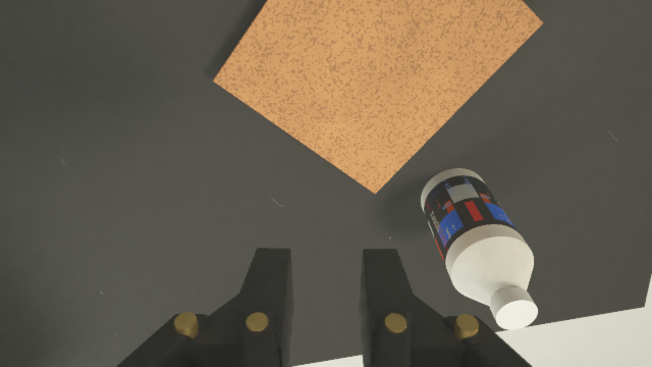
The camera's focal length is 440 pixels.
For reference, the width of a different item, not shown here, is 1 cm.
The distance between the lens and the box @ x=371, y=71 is 35.7 cm.
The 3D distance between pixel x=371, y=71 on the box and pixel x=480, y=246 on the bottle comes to 16.4 cm.
